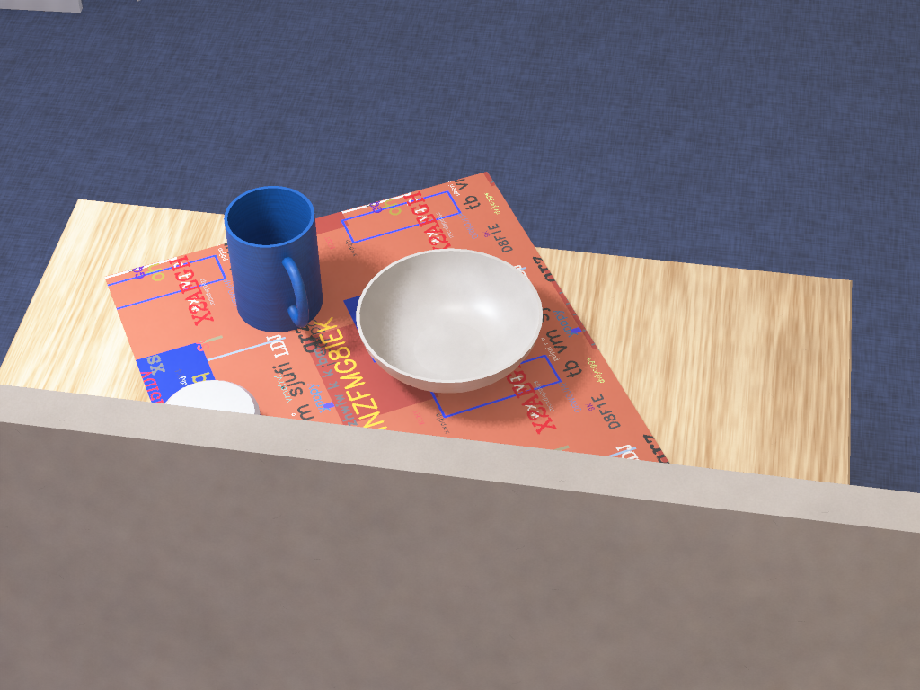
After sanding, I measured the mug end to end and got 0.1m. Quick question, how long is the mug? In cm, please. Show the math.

Physical size ≈ 10.0 cm, as given
So the length is 10.0 cm.
